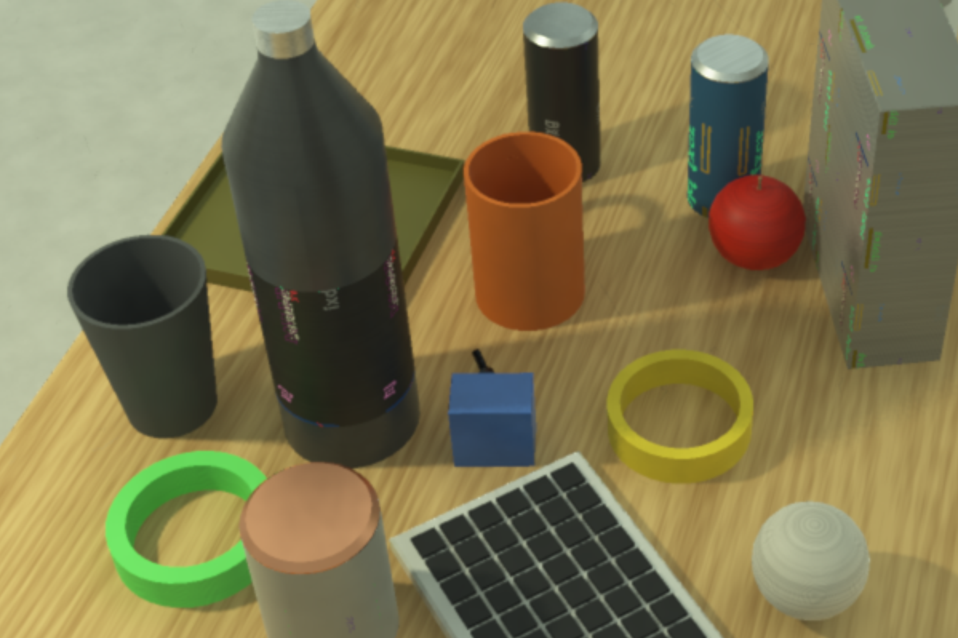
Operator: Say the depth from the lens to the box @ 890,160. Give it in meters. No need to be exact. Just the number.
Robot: 0.98
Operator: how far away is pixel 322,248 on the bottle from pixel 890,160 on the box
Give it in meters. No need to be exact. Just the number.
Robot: 0.33
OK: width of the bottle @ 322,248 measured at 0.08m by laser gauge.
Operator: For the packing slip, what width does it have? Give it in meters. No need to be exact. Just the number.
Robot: 0.08
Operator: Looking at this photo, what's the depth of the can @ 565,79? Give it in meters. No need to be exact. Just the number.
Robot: 1.1
